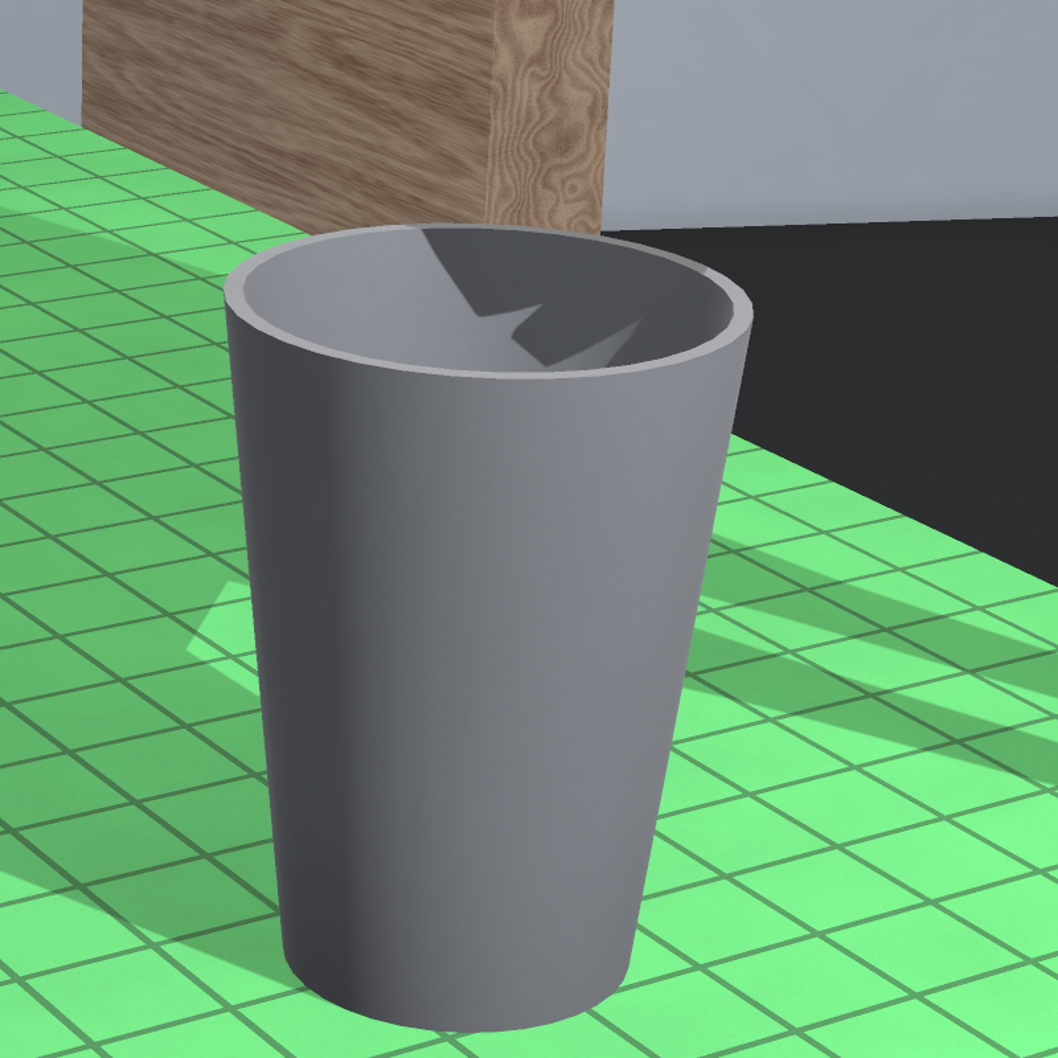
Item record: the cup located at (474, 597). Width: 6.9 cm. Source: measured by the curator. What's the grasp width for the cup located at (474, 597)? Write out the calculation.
Real size = 6.9 cm (your figure)
There's nothing to calculate: the width is 6.9 cm.
